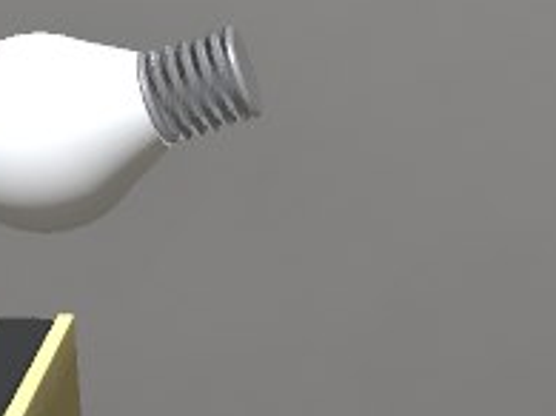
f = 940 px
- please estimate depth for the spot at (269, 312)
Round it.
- 8 inches
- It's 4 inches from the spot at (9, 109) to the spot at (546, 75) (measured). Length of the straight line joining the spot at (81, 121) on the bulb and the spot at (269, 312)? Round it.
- 3 inches
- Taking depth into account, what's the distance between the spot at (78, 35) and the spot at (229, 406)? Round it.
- 3 inches
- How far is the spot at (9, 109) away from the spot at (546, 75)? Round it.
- 4 inches
